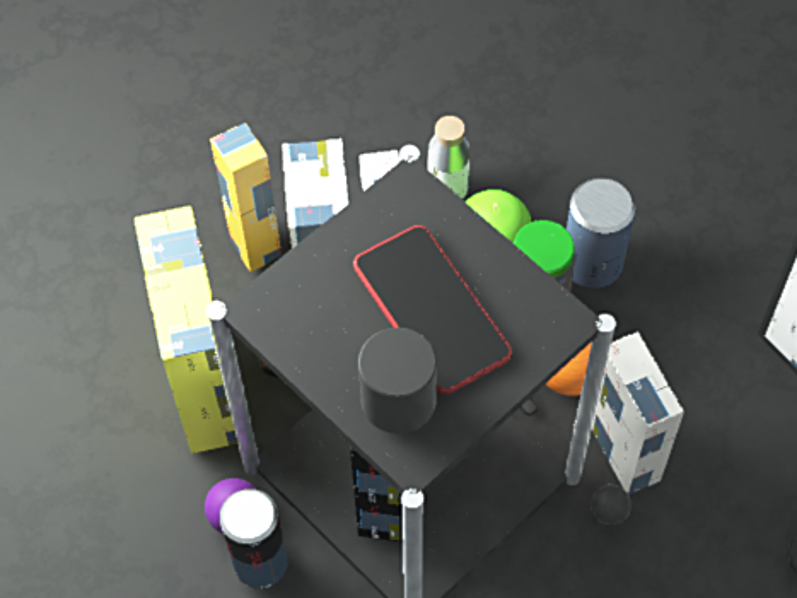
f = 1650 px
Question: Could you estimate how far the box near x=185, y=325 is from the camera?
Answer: 1.5 m

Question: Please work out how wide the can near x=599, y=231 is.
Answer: 0.06 m

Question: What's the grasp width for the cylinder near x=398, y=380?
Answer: 0.06 m

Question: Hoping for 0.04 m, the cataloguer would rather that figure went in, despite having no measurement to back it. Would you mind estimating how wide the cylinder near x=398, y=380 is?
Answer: 0.06 m

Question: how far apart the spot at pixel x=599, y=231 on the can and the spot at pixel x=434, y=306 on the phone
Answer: 0.35 m

